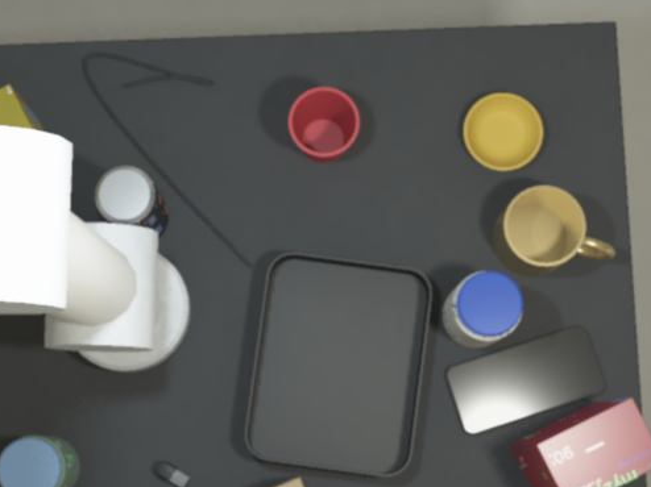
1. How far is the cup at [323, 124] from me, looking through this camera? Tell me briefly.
Its depth is about 1.4 meters.
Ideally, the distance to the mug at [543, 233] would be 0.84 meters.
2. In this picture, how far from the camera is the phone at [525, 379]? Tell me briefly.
1.36 meters or so.
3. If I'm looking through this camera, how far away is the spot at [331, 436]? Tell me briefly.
I'd say 1.36 meters.
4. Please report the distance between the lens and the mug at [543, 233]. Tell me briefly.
I'd estimate 1.39 meters.
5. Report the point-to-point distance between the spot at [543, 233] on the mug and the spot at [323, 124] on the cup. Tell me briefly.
approx 0.24 meters
